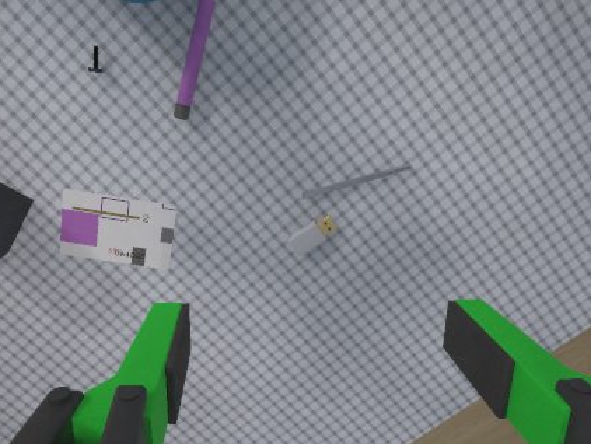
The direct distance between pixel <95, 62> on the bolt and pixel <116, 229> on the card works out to 12.3 cm.
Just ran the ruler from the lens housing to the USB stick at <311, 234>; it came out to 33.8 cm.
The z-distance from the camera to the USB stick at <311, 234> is 33.8 cm.
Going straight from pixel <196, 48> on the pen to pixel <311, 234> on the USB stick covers 15.8 cm.
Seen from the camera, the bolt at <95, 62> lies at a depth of 28.1 cm.
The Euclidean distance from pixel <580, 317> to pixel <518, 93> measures 20.4 cm.
